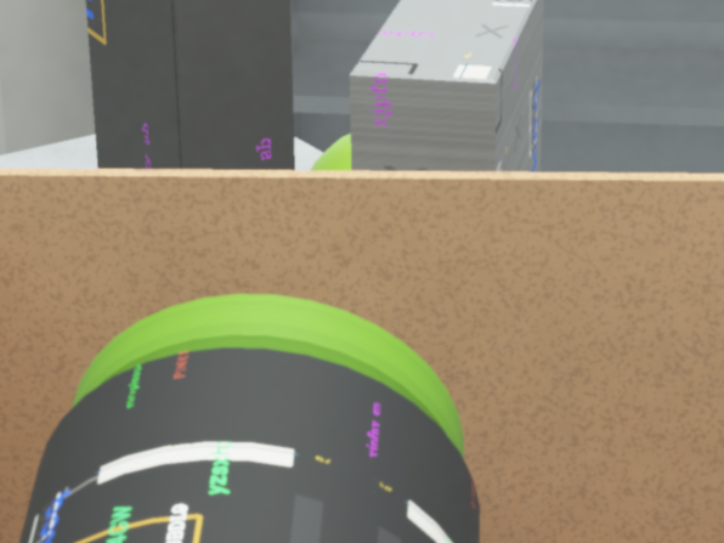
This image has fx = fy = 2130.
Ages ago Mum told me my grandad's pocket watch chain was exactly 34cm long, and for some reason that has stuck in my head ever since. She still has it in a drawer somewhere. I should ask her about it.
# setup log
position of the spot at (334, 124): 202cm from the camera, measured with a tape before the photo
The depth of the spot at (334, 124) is 202cm.
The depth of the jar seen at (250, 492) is 29cm.
